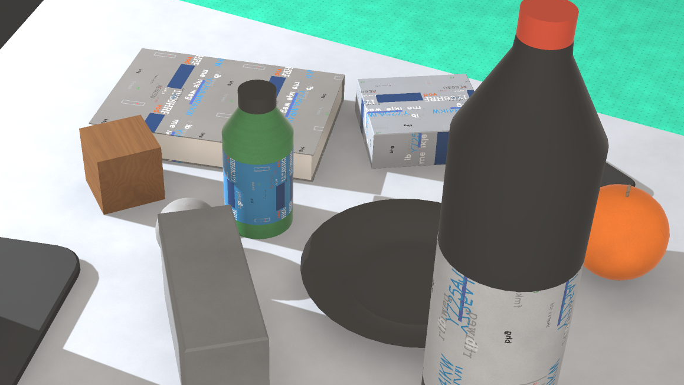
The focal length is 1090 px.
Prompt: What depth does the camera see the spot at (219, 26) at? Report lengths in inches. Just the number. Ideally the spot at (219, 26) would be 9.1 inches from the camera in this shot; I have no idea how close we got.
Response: 46.3

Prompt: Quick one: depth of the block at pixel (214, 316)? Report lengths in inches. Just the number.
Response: 27.4

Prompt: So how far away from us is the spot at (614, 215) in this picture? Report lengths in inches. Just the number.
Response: 32.4

